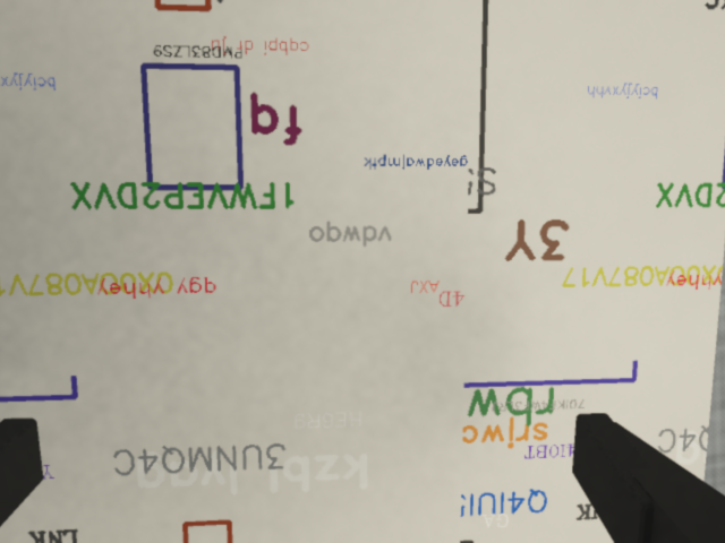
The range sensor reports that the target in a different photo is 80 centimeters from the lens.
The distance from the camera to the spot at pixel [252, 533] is 16.2 centimeters.
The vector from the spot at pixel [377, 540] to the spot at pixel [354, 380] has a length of 4.2 centimeters.
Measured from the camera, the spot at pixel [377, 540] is 16.4 centimeters away.
